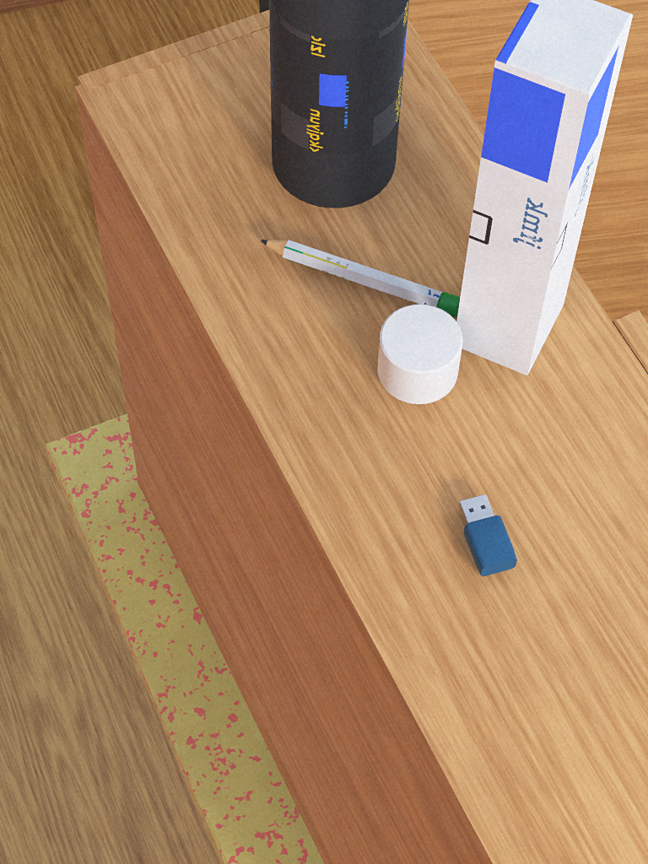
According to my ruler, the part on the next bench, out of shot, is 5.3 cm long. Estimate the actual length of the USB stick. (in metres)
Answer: 0.035 m
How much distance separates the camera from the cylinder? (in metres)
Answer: 0.758 m
